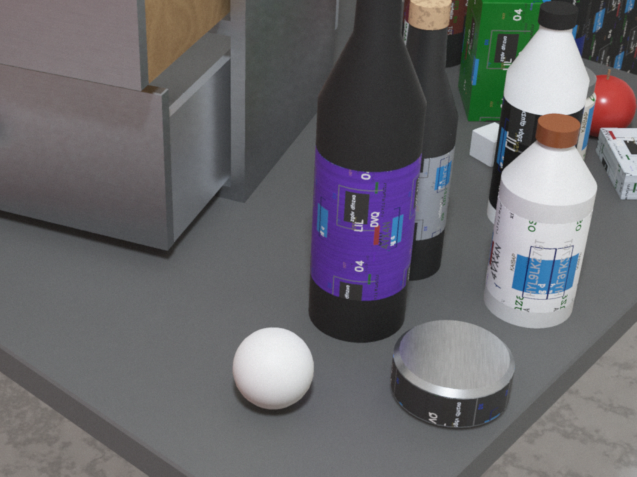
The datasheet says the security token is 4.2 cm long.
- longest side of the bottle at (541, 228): 17 cm.
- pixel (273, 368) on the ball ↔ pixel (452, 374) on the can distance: 12 cm.
